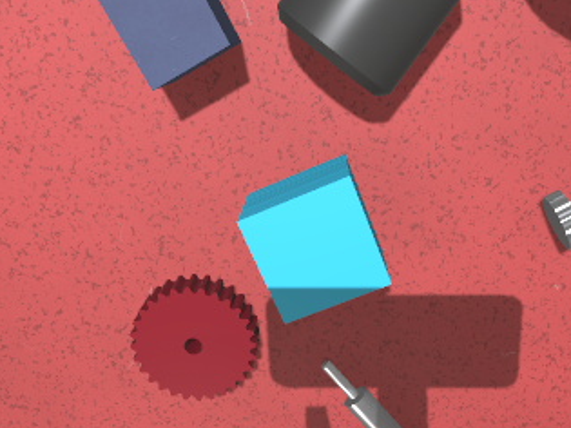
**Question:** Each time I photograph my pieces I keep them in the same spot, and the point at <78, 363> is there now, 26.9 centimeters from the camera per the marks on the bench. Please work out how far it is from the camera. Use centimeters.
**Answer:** 26.9 centimeters

